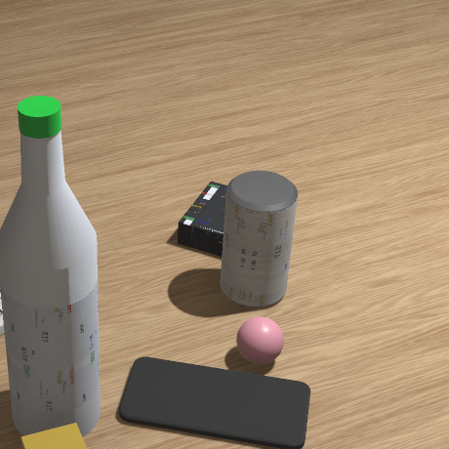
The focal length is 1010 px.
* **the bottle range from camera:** 73.9 centimetres.
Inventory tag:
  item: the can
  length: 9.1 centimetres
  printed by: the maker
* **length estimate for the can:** 9.1 centimetres.
